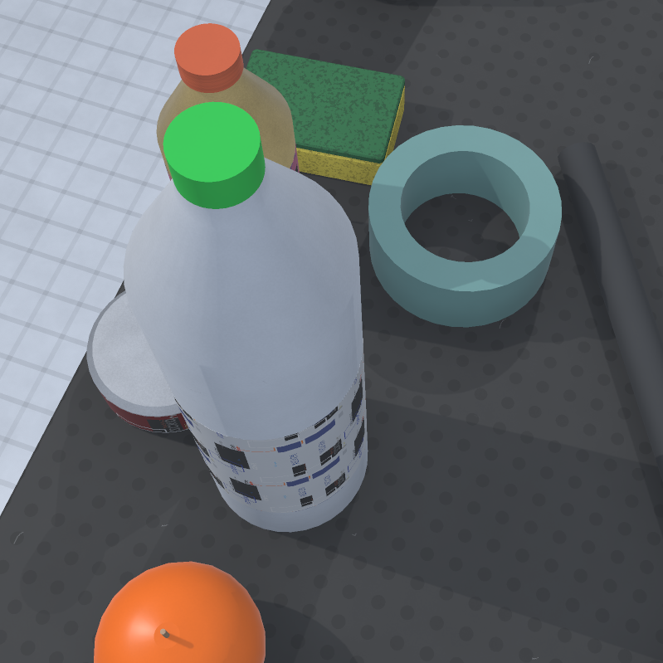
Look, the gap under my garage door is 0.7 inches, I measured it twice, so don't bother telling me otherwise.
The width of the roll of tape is 4.3 inches.
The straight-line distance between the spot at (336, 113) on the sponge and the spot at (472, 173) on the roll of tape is 3.7 inches.
